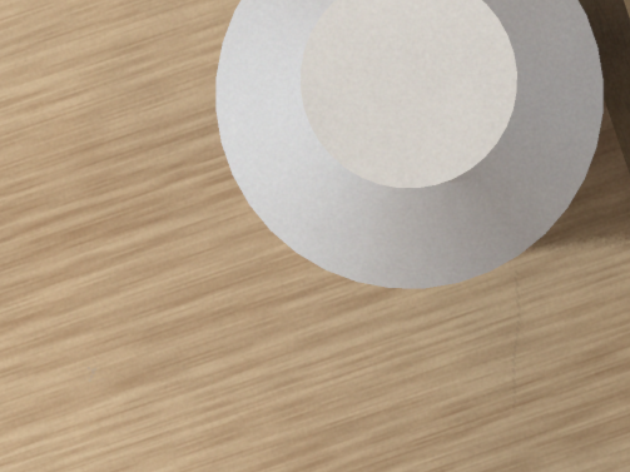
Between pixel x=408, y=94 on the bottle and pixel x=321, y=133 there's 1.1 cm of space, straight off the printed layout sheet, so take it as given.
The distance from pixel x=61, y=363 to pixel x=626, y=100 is 11.3 cm.
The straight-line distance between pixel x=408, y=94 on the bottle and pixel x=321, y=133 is 1.1 cm.
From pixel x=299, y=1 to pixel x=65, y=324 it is 11.5 cm.
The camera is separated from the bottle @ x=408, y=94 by 19.9 cm.
